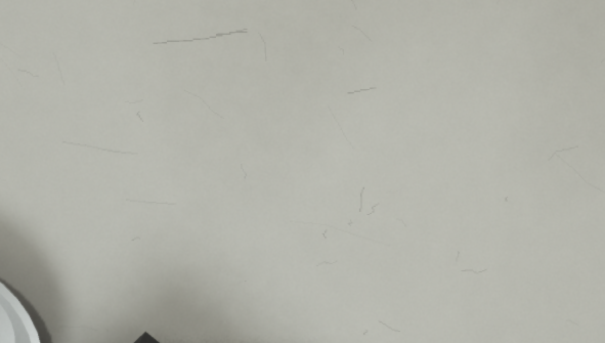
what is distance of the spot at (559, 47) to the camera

around 7.1 in

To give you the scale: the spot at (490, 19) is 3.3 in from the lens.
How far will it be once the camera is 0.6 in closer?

2.7 in

